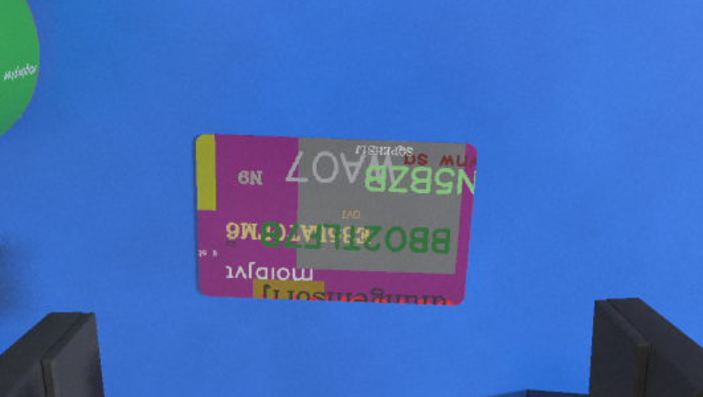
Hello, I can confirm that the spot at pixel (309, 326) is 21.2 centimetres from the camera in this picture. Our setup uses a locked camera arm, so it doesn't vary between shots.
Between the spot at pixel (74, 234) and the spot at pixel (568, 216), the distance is 15.7 centimetres.
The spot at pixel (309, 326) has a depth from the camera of 21.2 centimetres.
